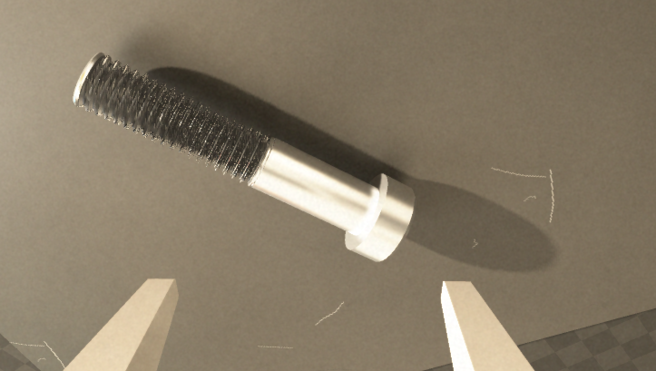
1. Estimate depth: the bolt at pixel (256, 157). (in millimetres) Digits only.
179
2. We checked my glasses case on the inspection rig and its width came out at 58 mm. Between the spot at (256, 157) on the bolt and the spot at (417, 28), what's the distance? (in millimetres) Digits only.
70
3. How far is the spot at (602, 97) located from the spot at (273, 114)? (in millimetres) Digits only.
119
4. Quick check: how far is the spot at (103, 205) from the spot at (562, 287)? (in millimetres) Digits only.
201
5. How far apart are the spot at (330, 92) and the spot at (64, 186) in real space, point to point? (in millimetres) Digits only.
115
